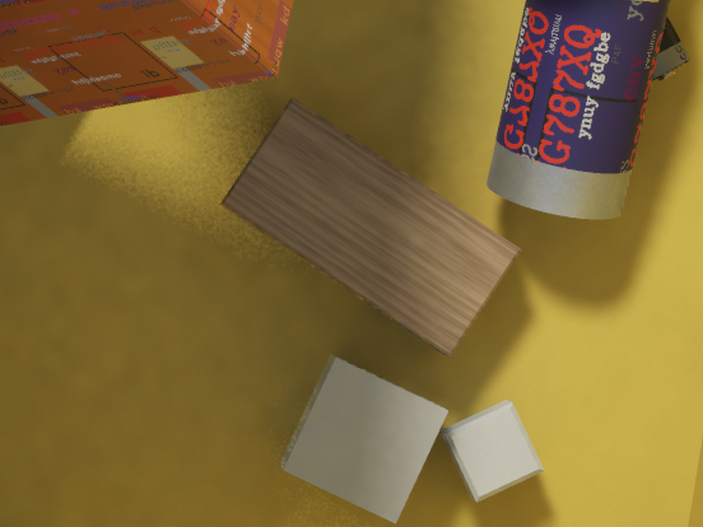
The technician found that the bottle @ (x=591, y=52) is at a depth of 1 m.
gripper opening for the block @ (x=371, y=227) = 0.04 m
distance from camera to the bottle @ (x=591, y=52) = 1 m
